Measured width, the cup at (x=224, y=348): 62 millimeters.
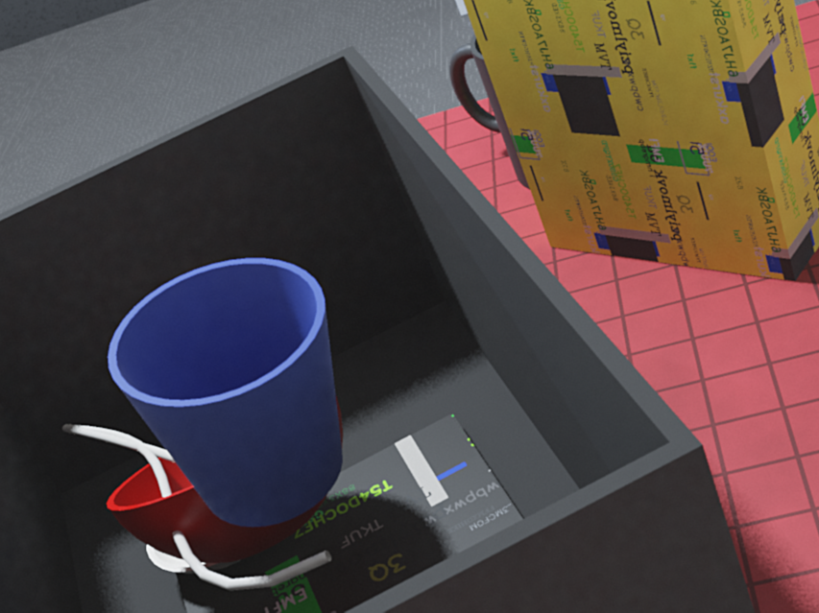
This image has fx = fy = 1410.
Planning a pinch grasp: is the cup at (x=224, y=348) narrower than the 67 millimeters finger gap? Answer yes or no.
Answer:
Yes
